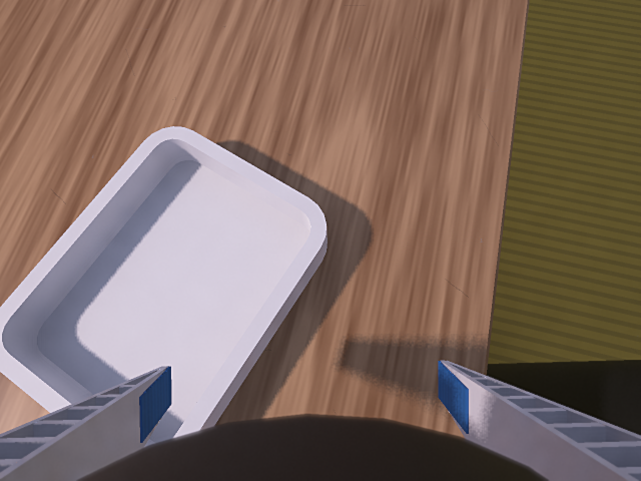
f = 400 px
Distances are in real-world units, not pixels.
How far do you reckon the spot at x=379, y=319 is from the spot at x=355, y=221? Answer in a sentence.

Measured in 3D, the distance from the spot at x=379, y=319 to the spot at x=355, y=221 is 54 mm.

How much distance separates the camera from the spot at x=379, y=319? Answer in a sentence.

The spot at x=379, y=319 has a depth from the camera of 201 mm.

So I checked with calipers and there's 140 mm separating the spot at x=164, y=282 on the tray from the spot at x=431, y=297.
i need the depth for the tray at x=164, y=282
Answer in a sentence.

Measured from the camera, the tray at x=164, y=282 is 210 mm away.

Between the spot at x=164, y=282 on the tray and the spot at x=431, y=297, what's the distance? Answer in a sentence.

Measured in 3D, the distance from the spot at x=164, y=282 on the tray to the spot at x=431, y=297 is 140 mm.

